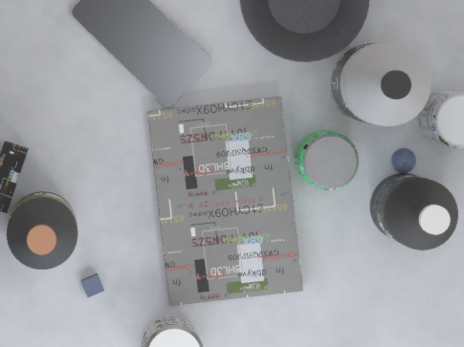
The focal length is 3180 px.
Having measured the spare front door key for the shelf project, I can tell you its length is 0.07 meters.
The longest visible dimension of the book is 0.22 meters.
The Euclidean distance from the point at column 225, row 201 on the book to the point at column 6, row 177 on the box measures 0.25 meters.
